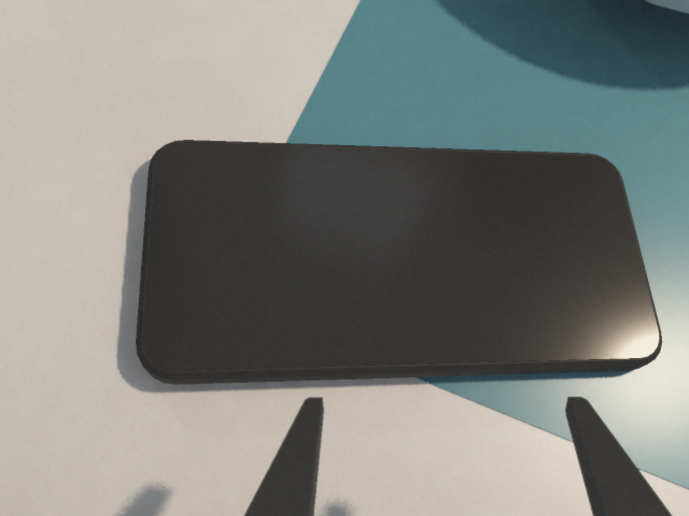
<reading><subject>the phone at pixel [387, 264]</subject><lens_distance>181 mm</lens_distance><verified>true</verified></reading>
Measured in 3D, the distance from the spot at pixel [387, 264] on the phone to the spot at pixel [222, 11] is 106 mm.
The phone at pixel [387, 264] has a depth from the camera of 181 mm.
